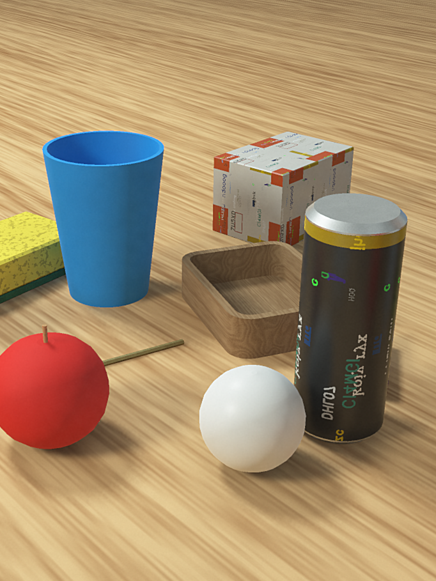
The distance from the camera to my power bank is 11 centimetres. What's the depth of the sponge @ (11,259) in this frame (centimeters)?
Somewhere near 64.8 centimetres.
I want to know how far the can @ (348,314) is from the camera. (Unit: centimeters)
Somewhere near 46.2 centimetres.
